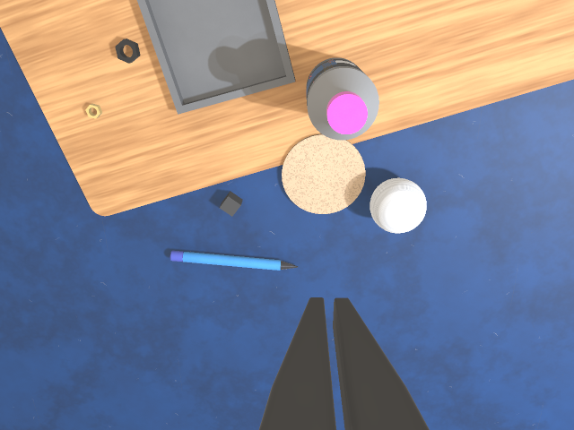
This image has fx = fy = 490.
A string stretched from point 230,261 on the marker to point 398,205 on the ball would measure 20 cm.
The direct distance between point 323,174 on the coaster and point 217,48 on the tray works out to 16 cm.
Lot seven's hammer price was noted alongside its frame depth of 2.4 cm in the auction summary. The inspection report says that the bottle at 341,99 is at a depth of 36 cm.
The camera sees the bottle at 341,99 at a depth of 36 cm.
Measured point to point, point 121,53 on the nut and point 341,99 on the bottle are 24 cm apart.
